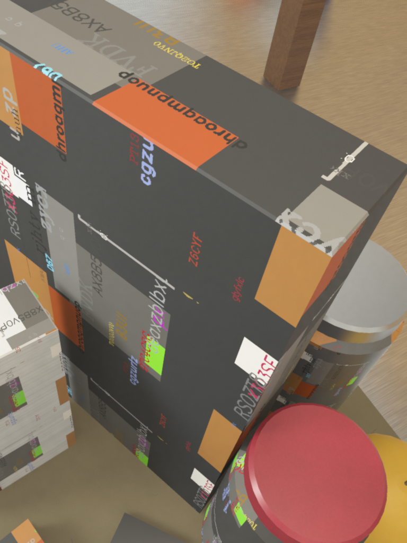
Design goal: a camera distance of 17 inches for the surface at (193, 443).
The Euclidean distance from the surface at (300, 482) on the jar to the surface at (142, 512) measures 6.3 inches.
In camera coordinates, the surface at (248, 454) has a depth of 9.2 inches.
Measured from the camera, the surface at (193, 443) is 10.9 inches away.
